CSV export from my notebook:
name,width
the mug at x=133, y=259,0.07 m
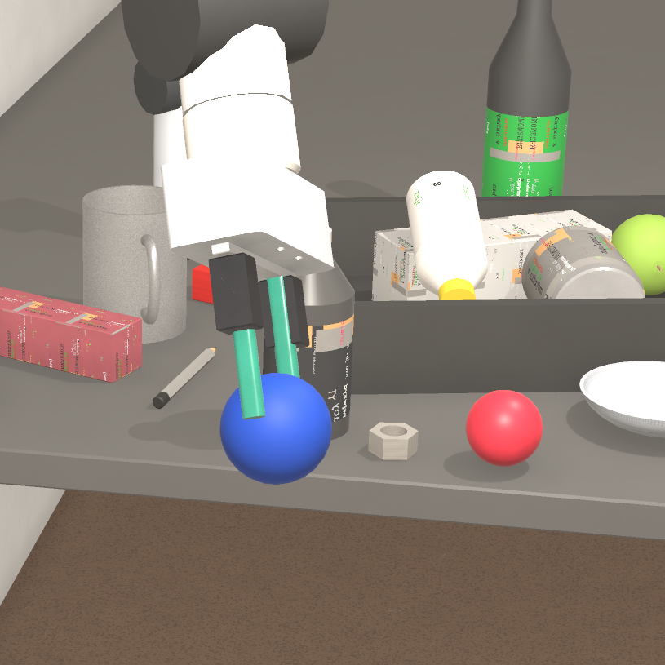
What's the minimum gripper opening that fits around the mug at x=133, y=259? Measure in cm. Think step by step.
Real size ≈ 7.0 cm (as stated)
There's nothing to calculate: the width is 7.0 cm.
